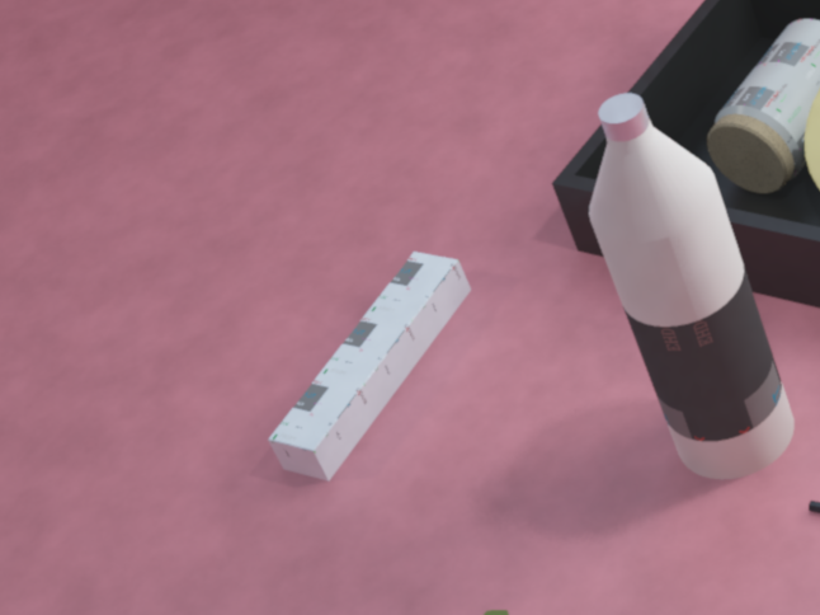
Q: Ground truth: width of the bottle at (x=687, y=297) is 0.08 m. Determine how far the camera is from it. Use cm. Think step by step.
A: True span ≈ 8.0 cm (given)
Opposite edges: (623, 305), (743, 265)
Span in the image = sqrt((743 - 623)^2 + (305 - 265)^2) = 126 px
Focal length ≈ 2280 px
Distance = focal length * true span / span in the image = 2280 * 8.0 / 126 = 144.8 cm
